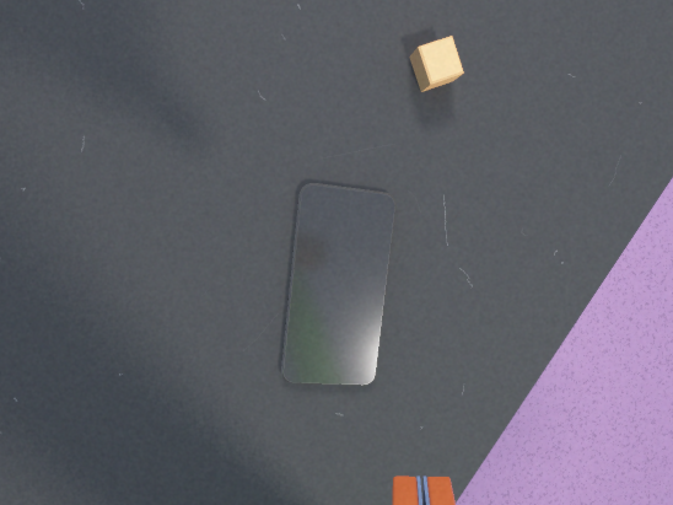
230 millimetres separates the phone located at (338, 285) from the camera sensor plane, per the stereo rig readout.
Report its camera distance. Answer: 230 millimetres
